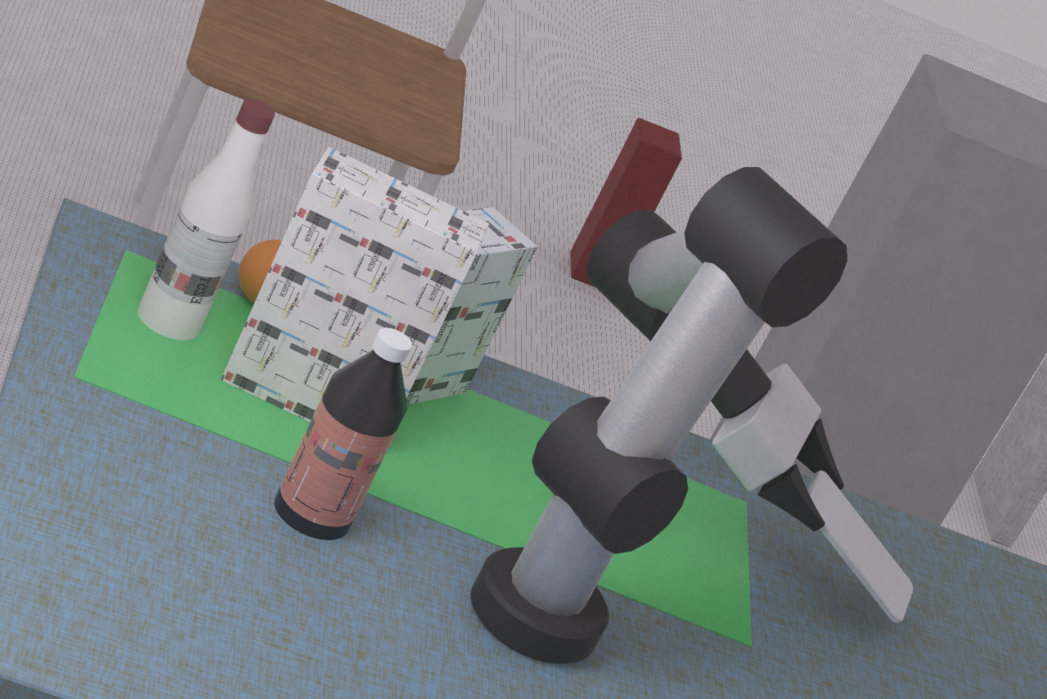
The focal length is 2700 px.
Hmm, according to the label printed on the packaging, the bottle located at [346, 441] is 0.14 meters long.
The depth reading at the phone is 1.82 meters.
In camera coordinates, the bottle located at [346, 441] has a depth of 1.61 meters.
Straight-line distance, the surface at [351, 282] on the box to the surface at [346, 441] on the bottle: 0.13 meters.
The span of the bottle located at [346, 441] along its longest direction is 0.14 meters.
